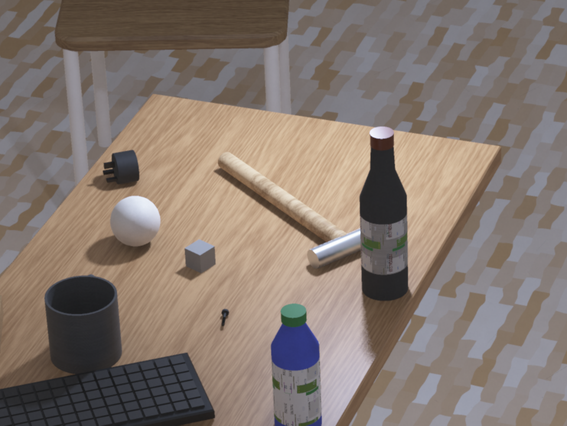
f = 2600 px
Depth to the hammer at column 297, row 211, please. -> 3.48 m
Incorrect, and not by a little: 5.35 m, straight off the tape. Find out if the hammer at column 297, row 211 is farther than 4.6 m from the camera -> Yes
